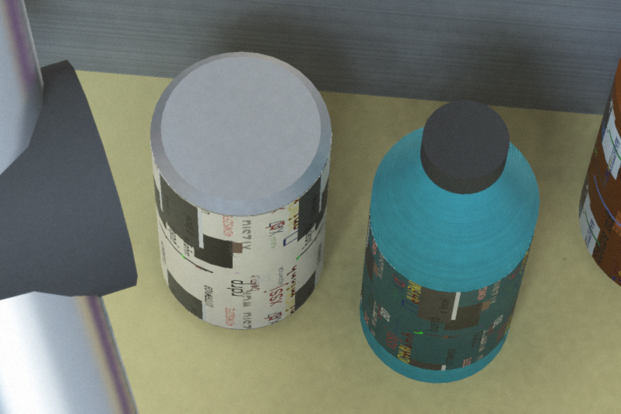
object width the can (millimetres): 64
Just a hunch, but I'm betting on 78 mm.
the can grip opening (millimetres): 64
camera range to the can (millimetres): 912
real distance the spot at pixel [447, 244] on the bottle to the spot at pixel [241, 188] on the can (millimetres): 76
